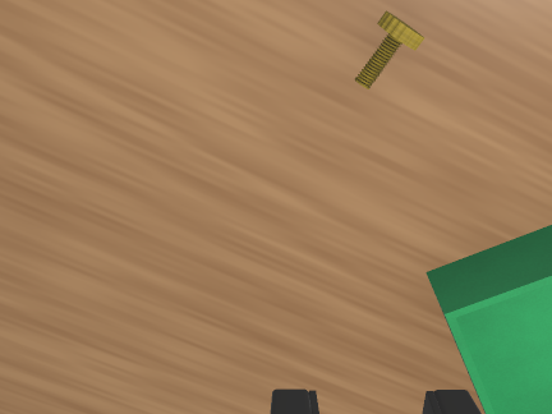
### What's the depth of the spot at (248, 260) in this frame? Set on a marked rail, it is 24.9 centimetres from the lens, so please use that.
The answer is 24.9 centimetres.

